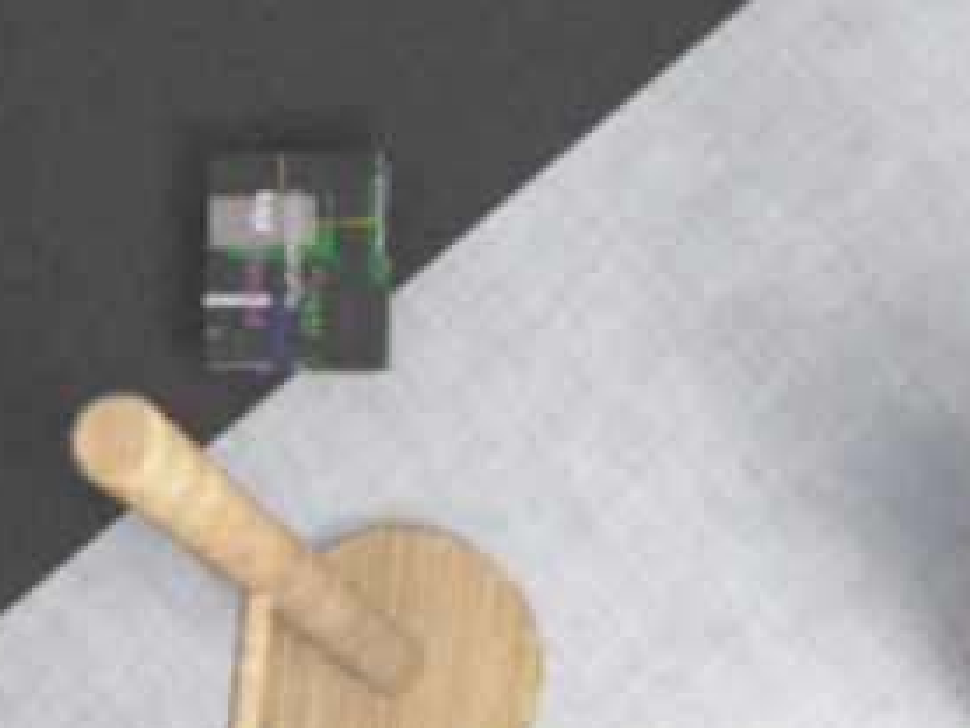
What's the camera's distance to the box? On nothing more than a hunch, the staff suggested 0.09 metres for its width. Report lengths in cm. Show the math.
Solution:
Physical span ≈ 7.4 cm
Edges: (208, 262), (390, 262)
Apparent span = 390 − 208 = 182 px
Focal length ≈ 3910 px
Depth = focal length × physical span ÷ apparent span = 3910 × 7.4 ÷ 182 = 159.0 cm
